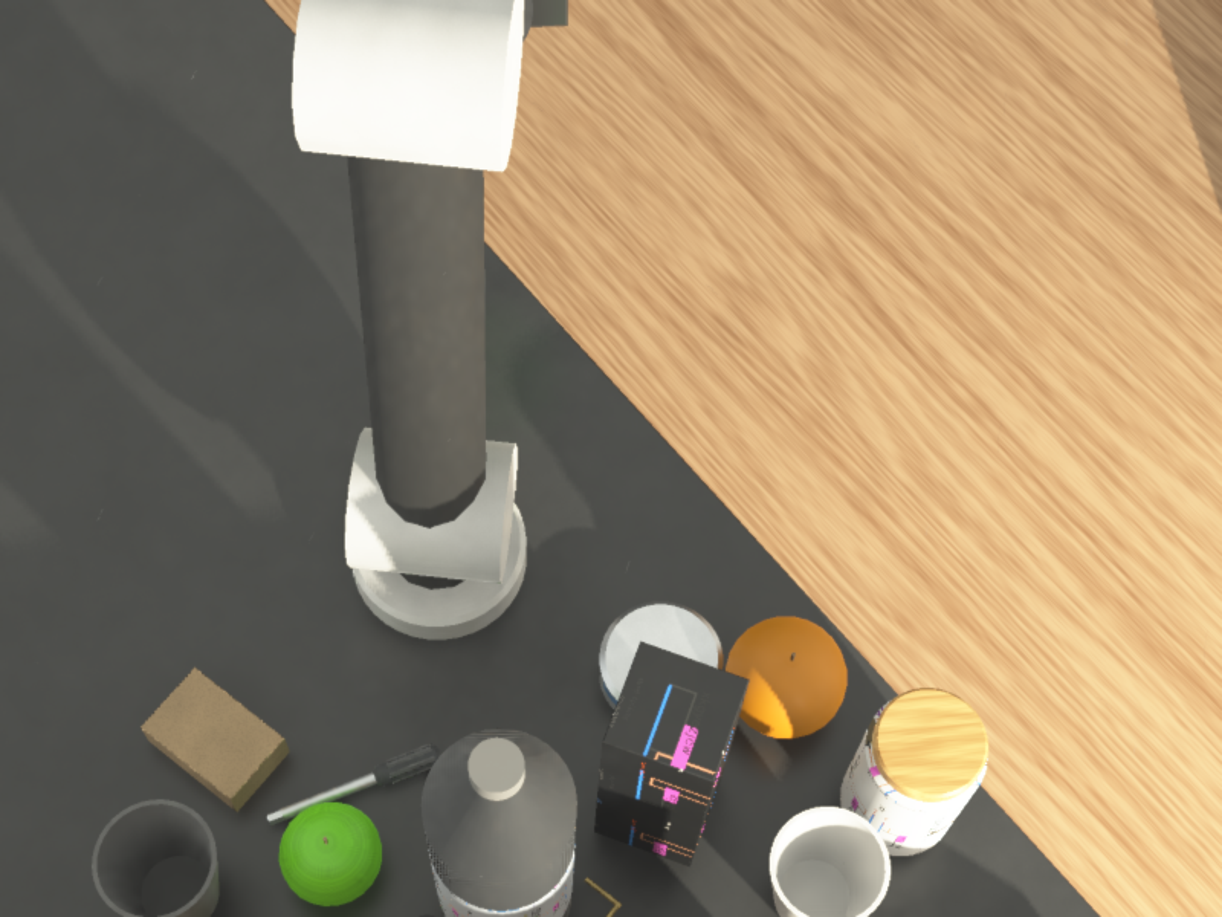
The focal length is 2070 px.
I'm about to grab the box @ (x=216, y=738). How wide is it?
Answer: About 0.2ft.
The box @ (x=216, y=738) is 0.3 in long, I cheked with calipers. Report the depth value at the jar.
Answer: About 4.2ft.
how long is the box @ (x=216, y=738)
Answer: 0.3 in can't be right. It looks like about 0.3ft.
